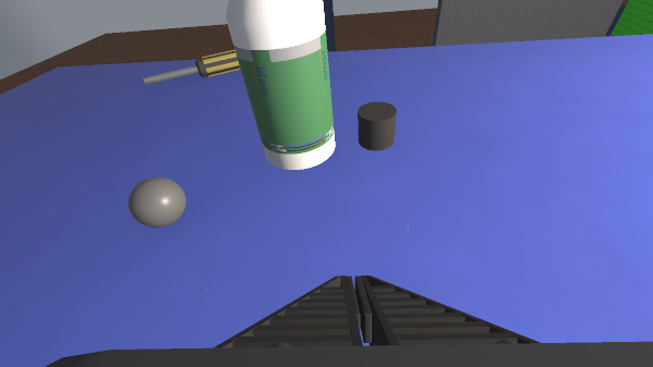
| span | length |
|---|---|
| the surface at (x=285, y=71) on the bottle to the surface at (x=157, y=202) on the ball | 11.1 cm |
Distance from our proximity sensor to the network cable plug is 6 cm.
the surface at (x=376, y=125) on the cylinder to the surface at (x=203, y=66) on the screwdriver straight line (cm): 27.6
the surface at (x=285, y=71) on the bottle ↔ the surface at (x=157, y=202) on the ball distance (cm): 11.1
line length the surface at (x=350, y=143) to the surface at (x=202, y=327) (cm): 17
